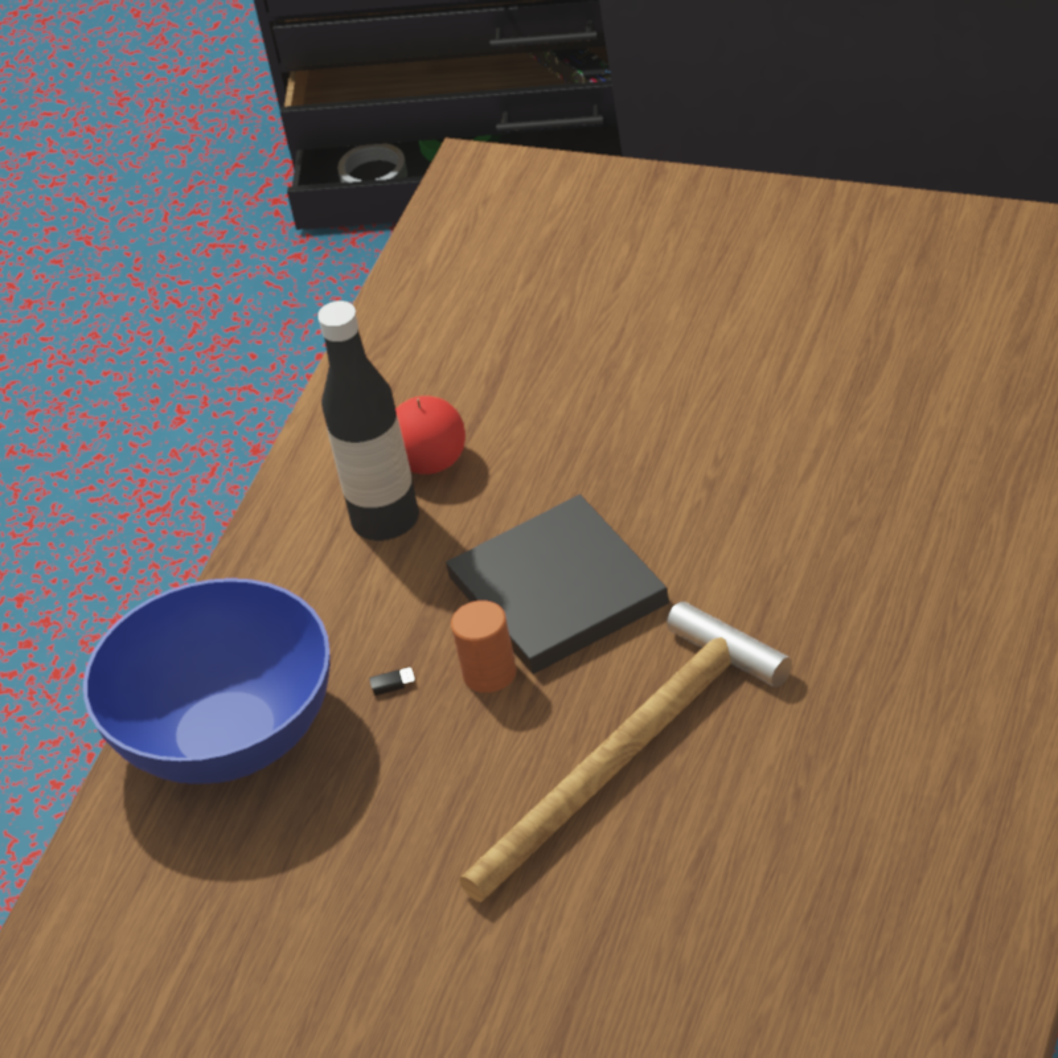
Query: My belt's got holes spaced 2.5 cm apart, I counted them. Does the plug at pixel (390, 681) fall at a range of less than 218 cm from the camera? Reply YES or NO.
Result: NO
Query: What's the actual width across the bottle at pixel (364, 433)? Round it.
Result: About 6 cm
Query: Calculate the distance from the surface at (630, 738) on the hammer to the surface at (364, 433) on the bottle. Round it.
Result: About 36 cm
